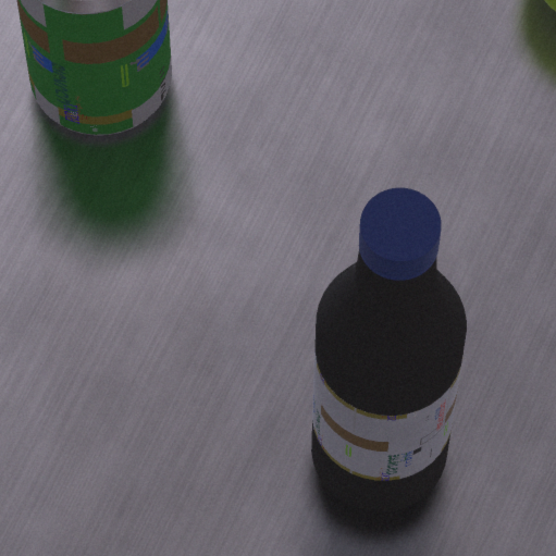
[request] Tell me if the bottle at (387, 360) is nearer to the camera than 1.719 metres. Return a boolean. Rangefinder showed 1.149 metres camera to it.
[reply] true
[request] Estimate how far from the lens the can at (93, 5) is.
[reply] roughly 1.254 metres
